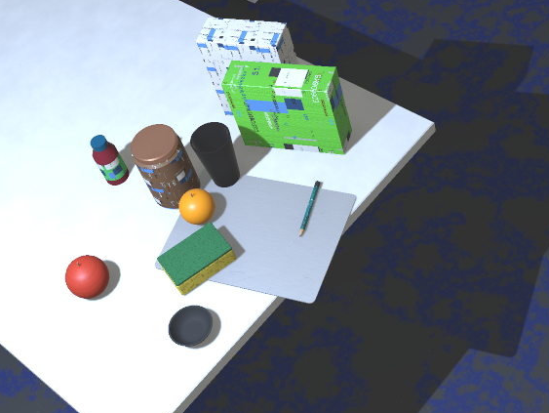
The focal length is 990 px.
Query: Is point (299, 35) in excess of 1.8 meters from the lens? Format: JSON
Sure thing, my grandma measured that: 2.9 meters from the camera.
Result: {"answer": true}
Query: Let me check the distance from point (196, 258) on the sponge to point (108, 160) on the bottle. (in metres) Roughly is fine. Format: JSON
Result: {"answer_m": 0.3}
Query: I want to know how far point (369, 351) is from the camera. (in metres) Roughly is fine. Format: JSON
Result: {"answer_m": 2.2}
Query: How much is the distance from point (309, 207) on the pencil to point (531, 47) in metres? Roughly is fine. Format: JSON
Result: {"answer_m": 1.2}
